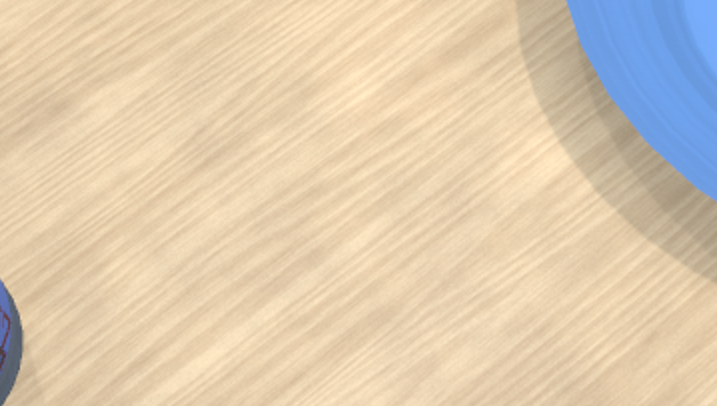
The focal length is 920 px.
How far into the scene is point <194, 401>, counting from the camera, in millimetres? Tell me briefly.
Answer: Roughly 241 millimeters from the viewpoint.
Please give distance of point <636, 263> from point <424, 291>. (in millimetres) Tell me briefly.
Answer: That's roughly 60 millimeters.
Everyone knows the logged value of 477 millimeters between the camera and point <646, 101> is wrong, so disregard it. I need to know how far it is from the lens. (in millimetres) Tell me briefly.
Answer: It's 277 millimeters away.
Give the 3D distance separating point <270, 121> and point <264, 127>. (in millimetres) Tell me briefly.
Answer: 3 millimeters or so.
